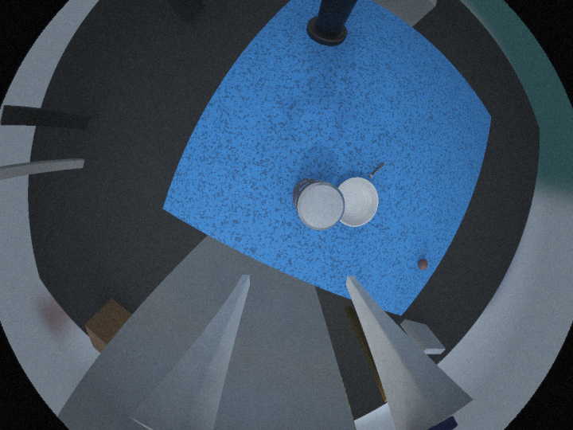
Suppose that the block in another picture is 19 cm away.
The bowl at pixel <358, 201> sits 36.8 cm from the camera.
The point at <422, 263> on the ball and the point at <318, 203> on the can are 37 cm apart.
